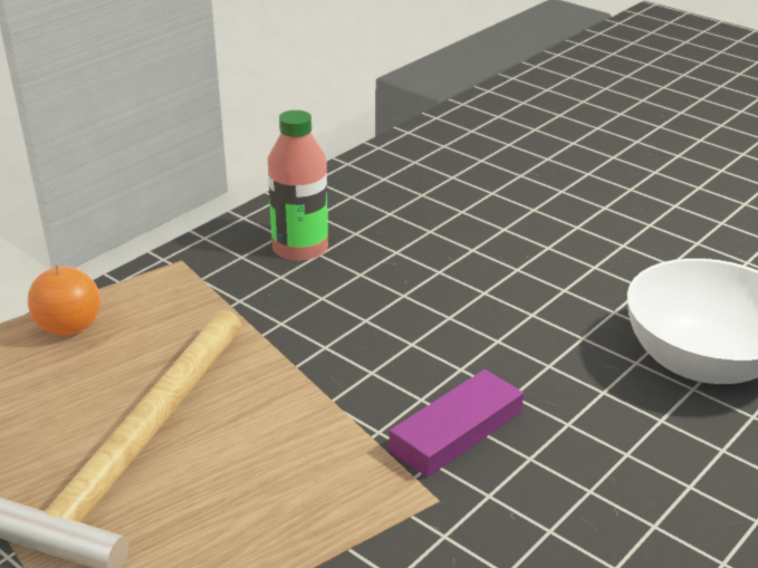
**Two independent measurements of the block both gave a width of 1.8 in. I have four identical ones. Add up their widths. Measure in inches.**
Going by the figure you gave, it's 7.2 in.

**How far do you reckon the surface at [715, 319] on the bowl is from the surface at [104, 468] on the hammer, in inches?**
It comes to 20.9 in.

